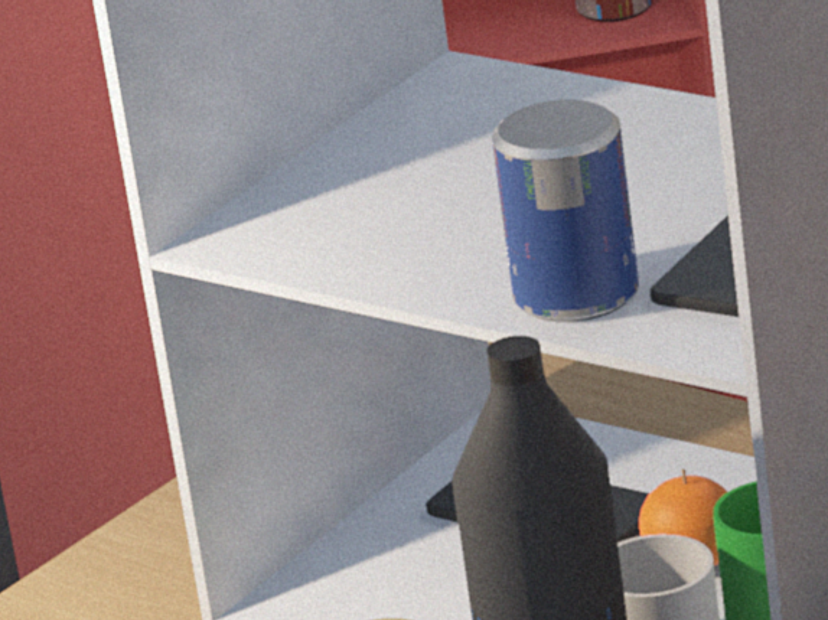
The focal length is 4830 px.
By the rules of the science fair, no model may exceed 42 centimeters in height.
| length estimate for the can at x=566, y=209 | 13 centimeters |
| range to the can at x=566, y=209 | 274 centimeters |
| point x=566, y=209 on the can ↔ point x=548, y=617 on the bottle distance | 24 centimeters |
